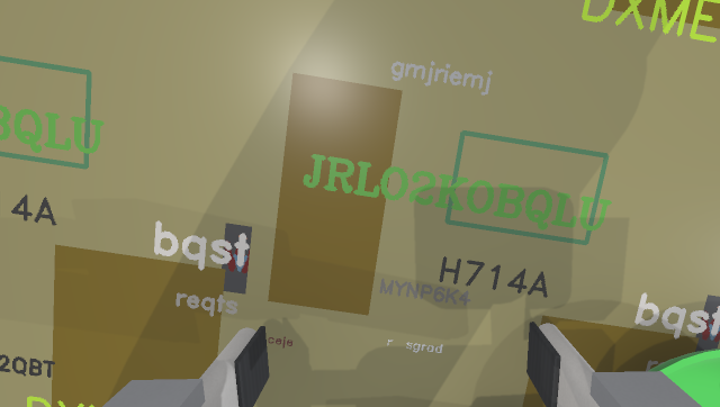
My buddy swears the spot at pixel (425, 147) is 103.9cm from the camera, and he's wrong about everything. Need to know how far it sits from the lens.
Roughly 13.7cm.
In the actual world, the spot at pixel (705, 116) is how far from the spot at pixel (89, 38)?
approx 23.7cm
